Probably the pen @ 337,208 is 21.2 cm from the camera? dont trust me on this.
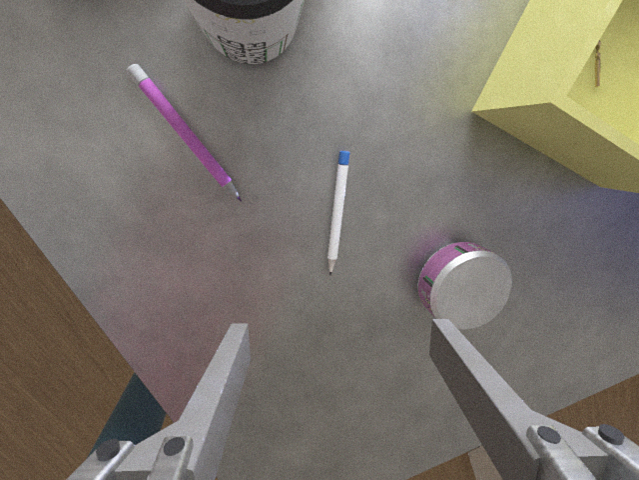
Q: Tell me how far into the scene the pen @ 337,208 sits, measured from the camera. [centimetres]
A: 28.5 cm
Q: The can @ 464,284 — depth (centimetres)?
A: 30.1 cm
